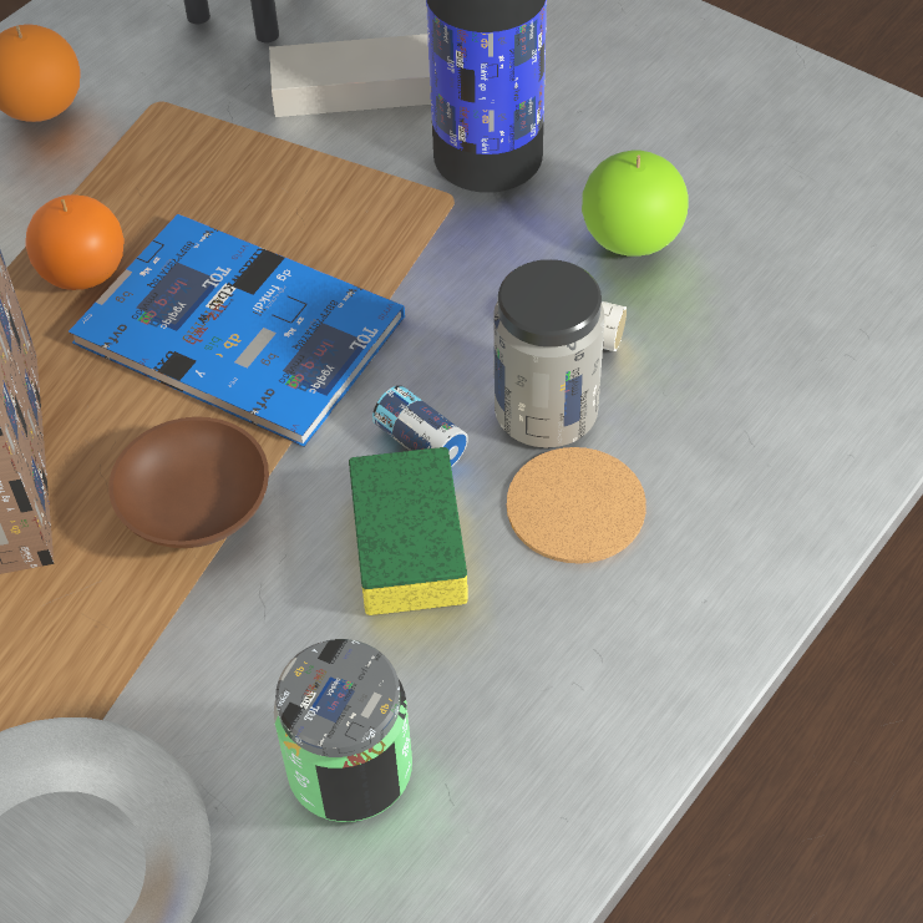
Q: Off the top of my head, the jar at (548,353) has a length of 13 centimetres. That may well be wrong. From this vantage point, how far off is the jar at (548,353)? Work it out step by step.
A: Physical size: about 13.1 cm
Edge pixels: (549, 259), (549, 446)
Size in the image = 446 - 259 = 187 px
Focal length: about 1660 px
Depth = focal length * physical size / size in the image = 1660 * 13.1 / 187 = 116.3 cm
